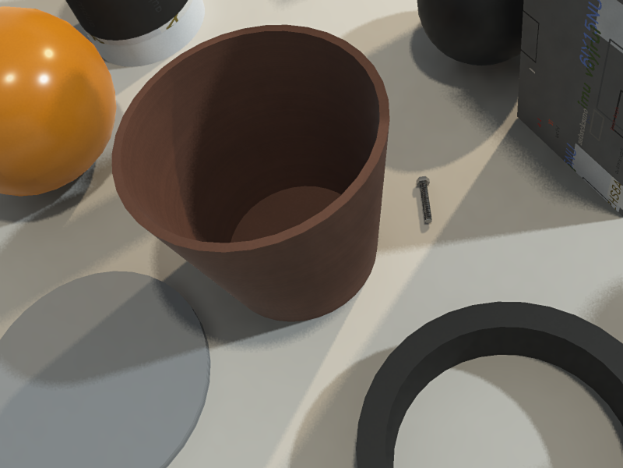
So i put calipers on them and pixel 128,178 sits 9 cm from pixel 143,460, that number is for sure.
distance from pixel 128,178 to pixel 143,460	9 cm
